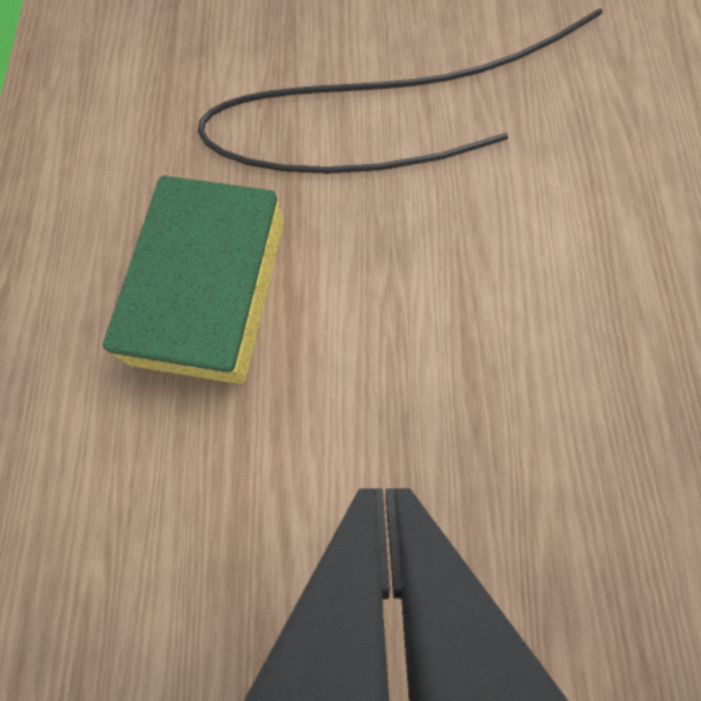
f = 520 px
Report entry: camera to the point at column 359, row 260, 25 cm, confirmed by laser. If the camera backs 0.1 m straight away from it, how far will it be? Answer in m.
That comes to 0.35 m.

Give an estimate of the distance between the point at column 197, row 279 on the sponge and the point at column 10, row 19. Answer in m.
1.772 m

